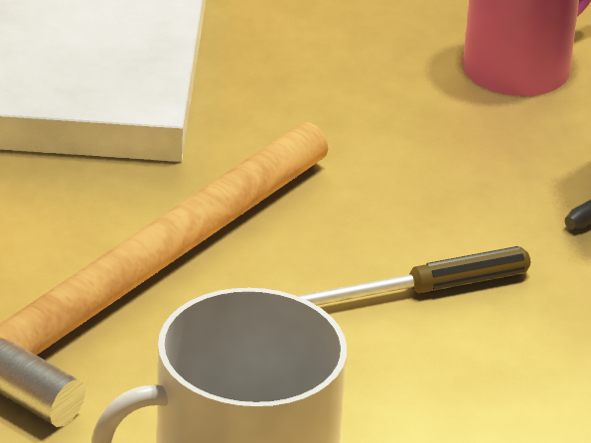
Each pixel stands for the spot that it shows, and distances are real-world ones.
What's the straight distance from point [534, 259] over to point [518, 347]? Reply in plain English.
Estimated: 0.08 meters.
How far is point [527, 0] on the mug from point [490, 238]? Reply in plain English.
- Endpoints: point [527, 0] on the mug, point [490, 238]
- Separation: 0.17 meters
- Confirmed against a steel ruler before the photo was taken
I get 0.17 meters.
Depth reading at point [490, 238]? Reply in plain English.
The depth is 1.62 meters.
